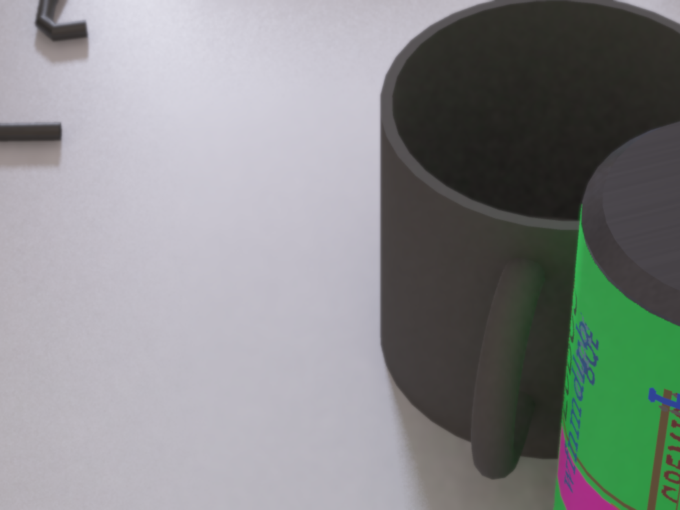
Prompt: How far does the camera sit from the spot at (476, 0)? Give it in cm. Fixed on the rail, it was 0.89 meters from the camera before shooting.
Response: 89cm.

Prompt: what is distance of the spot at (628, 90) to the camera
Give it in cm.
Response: 72.9cm.

